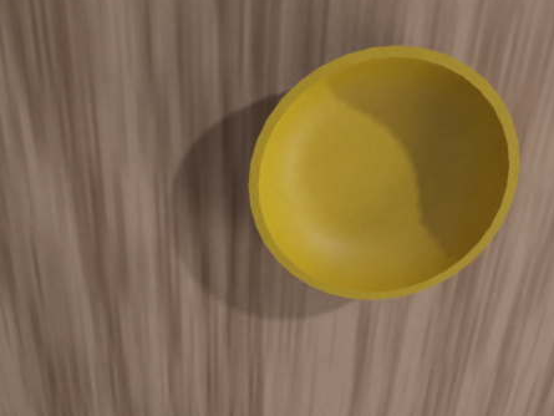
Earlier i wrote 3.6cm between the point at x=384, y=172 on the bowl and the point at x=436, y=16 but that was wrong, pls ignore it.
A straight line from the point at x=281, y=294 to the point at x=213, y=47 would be 9.2cm long.
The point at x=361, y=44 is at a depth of 18cm.
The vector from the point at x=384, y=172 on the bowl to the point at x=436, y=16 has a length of 4.9cm.
